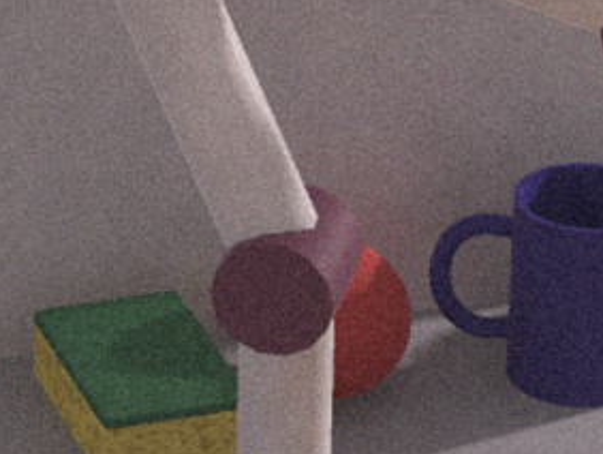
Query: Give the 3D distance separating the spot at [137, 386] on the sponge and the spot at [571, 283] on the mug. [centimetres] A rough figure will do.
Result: Around 20cm
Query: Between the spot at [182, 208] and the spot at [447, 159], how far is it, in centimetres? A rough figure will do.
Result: Around 13cm
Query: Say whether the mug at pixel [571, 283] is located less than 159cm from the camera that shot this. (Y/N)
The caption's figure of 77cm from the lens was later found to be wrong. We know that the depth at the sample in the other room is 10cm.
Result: N
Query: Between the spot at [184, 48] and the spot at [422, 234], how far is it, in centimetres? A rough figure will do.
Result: Around 37cm
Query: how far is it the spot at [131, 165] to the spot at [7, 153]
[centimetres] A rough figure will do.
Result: Around 6cm
